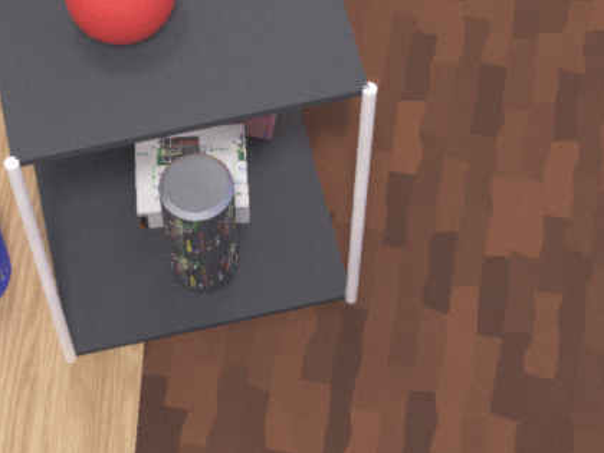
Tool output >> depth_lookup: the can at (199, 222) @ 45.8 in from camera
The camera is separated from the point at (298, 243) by 51.1 in.
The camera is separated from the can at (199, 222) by 45.8 in.
